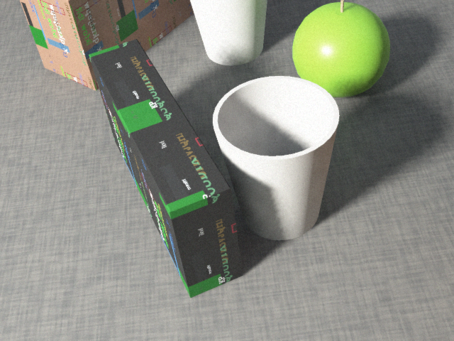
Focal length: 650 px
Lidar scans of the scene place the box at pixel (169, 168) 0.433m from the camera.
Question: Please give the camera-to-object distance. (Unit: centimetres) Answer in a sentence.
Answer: The box at pixel (169, 168) has a depth from the camera of 43.3 centimeters.

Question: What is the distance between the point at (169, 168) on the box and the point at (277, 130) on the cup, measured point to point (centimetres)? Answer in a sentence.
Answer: A string stretched from the point at (169, 168) on the box to the point at (277, 130) on the cup would measure 11.5 centimeters.

